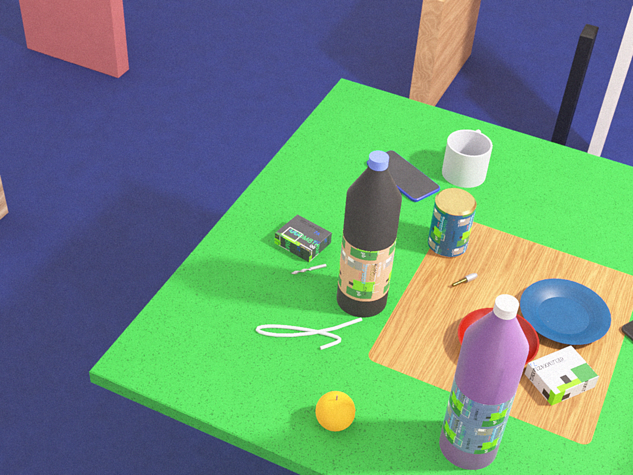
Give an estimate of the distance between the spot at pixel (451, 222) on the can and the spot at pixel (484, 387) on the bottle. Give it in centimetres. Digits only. 46
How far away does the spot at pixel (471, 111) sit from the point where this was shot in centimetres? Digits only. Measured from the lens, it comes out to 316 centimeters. 316
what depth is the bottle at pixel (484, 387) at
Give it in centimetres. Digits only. 126
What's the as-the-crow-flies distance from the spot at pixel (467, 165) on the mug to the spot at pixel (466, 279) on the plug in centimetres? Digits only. 28
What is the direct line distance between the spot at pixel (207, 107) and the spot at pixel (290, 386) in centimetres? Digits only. 177
